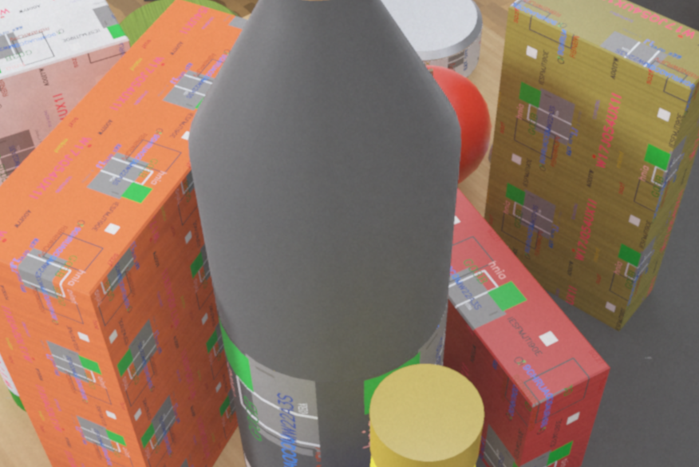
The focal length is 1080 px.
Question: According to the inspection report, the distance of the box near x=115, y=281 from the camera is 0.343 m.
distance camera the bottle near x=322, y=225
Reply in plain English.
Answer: The camera is 0.287 m from the bottle near x=322, y=225.

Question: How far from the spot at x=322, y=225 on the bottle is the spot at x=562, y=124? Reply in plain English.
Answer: I get 0.205 m.

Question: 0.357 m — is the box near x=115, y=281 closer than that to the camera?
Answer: yes

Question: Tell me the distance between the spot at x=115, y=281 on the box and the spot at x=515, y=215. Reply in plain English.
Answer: 0.235 m

